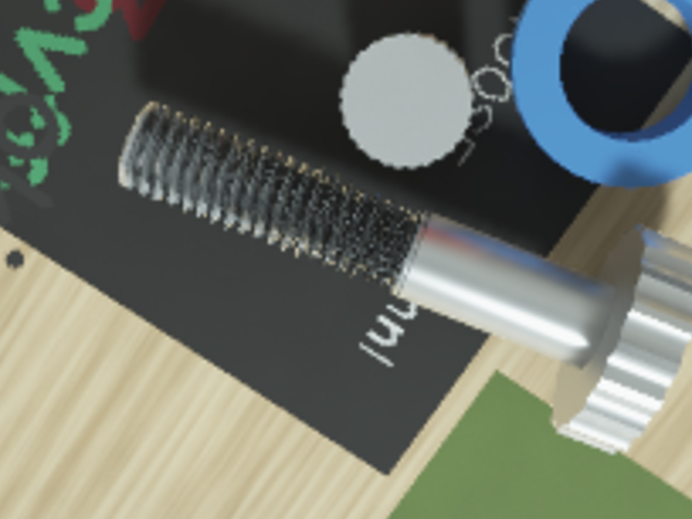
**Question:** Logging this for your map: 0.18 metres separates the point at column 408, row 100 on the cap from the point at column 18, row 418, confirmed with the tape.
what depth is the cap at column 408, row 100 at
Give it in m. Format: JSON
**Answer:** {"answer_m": 0.305}

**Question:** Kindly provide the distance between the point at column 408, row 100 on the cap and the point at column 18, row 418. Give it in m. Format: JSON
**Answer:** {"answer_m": 0.18}

